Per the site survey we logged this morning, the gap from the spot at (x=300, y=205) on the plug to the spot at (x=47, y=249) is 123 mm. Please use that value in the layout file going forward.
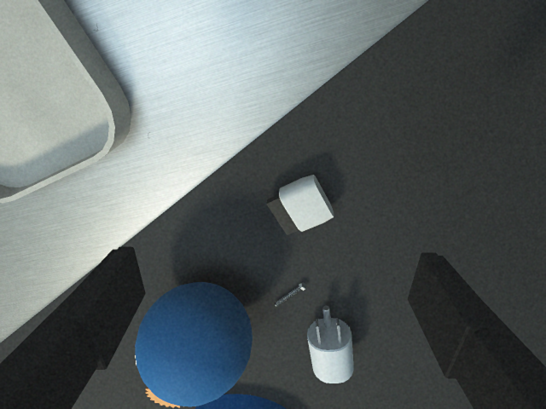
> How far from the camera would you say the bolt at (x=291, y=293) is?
145 mm
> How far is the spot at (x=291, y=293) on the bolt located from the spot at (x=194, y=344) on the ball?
51 mm
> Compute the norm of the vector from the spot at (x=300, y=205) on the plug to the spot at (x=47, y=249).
123 mm
